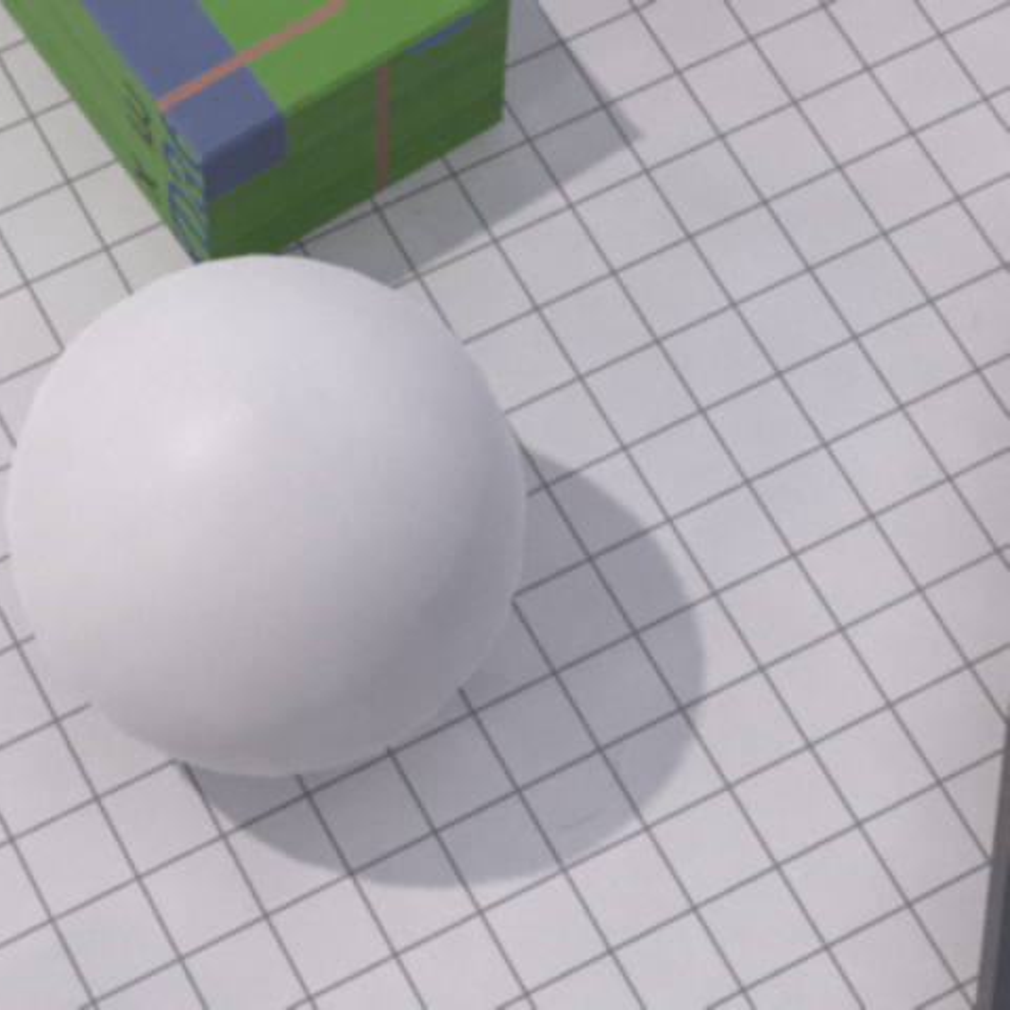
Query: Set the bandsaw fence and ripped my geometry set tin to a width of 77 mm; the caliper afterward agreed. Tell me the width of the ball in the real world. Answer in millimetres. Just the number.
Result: 65
